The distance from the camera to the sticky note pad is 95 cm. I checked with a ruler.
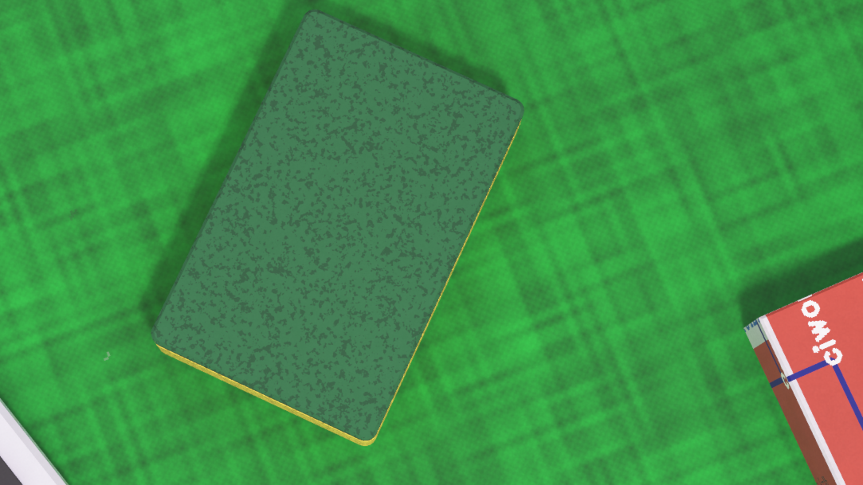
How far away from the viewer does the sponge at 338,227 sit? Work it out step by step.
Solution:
Real span ≈ 11.1 cm
Endpoints: (257, 396), (416, 54)
Span in the image = √((416 − 257)² + (396 − 54)²) = 377 px
Focal length ≈ 2250 px
Distance from the camera = focal length × real span / span in the image = 2250 × 11.1 / 377 = 66.2 cm
